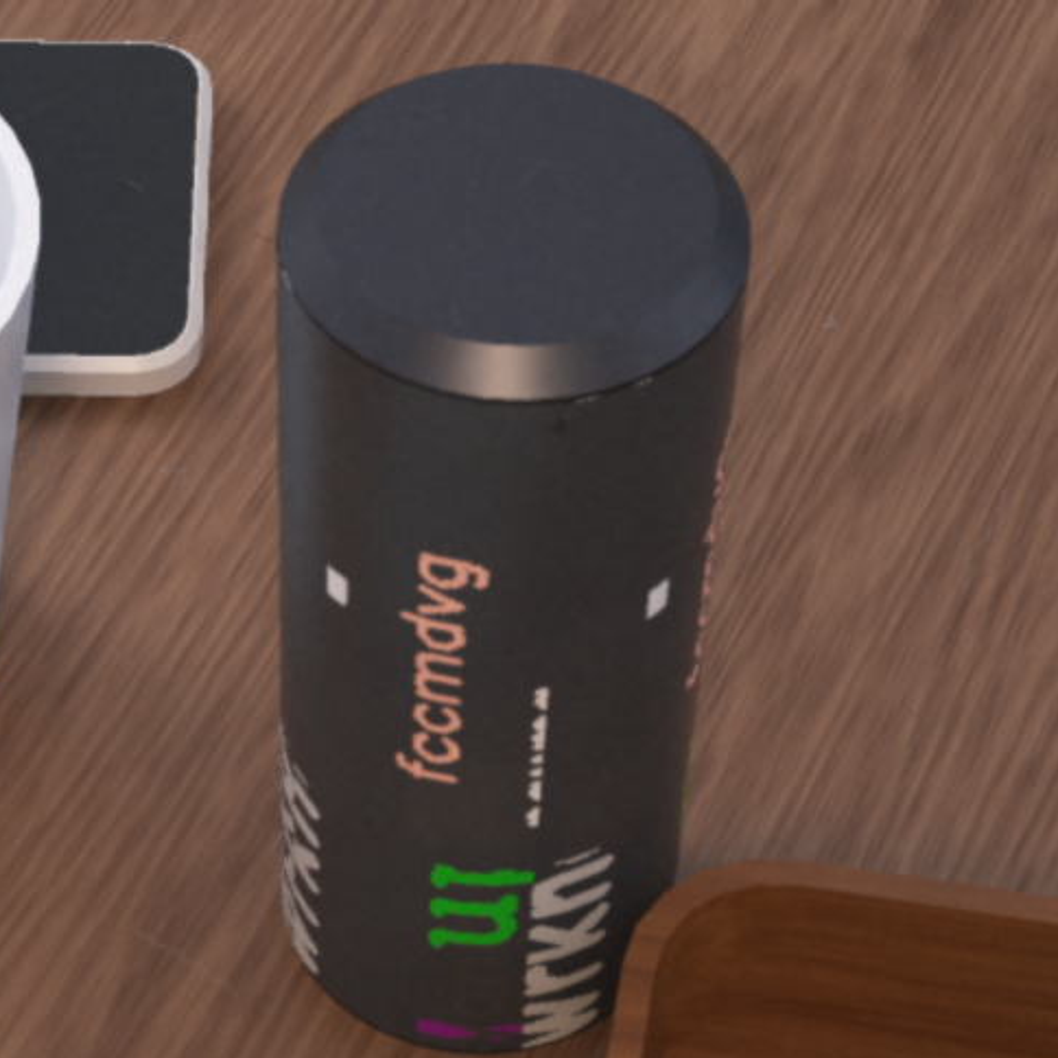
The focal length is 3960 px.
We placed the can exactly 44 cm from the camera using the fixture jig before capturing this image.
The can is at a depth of 44 cm.
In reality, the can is 5.1 cm wide.
